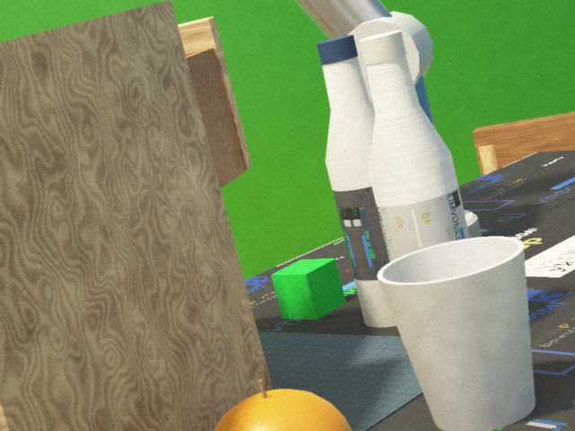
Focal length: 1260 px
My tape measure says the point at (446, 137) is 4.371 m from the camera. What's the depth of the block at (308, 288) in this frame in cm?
107.8 centimeters.
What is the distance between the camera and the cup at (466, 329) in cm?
73.3 centimeters.
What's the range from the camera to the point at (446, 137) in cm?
437.1 centimeters.
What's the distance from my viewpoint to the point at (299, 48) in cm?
419 centimeters.
